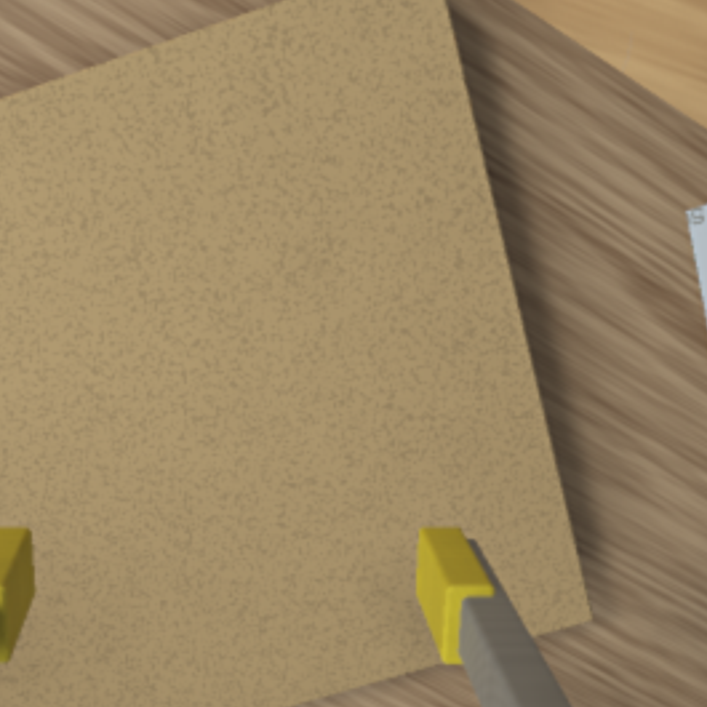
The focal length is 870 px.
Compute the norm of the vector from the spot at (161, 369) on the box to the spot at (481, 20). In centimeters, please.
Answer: Around 14.9 cm.
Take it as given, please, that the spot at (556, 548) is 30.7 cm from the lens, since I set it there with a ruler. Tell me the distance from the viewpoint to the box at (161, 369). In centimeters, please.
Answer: Around 26.3 cm.
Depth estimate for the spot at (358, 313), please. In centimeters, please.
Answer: Around 26.9 cm.
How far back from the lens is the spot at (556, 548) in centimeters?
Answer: 30.7 cm.
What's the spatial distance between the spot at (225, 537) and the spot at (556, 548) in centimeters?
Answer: Around 11 cm.
